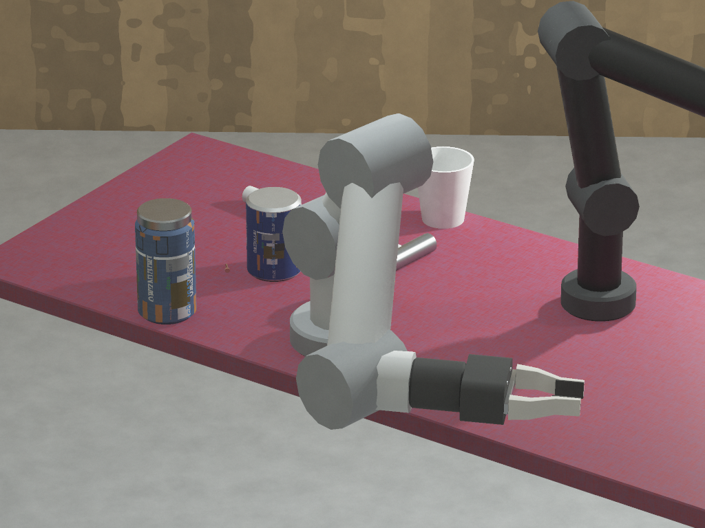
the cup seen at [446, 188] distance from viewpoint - 4.55 meters
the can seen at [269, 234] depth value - 4.41 meters
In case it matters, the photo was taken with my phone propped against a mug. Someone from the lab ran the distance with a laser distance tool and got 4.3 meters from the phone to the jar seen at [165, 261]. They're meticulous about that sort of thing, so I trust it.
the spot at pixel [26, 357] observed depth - 6.06 meters
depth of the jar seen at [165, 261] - 4.3 meters
